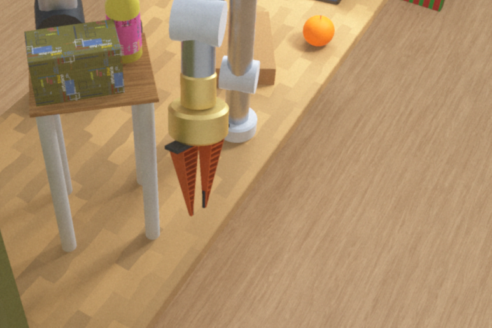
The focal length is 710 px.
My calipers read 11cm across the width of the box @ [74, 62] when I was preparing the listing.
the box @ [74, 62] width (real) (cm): 11
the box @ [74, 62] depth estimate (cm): 84
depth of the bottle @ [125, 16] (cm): 88
